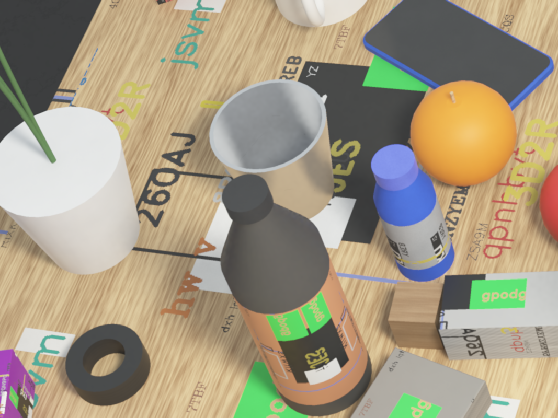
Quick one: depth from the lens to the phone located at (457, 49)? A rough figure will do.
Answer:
about 1.6 metres
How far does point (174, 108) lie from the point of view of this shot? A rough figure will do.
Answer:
about 1.6 metres
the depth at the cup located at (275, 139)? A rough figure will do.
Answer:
about 1.5 metres
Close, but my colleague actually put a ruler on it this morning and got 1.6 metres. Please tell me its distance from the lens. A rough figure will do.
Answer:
1.6 metres
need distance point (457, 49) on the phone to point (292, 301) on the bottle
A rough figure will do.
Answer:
about 0.4 metres
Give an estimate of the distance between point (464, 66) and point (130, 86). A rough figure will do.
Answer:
about 0.3 metres
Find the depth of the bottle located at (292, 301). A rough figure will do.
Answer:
about 1.4 metres
